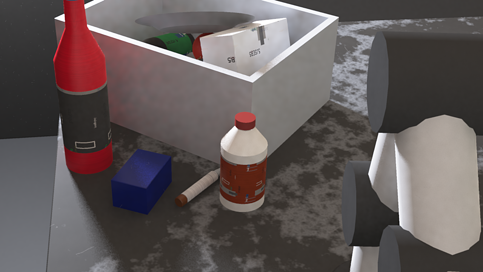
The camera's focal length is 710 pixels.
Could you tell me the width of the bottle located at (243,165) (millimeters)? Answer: approx. 67 millimetres
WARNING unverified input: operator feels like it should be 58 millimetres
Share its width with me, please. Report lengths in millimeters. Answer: approx. 67 millimetres
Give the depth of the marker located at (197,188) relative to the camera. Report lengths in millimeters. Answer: approx. 1090 millimetres
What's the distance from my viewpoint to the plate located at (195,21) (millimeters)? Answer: approx. 1198 millimetres
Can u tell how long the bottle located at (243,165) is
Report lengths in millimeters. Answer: approx. 154 millimetres
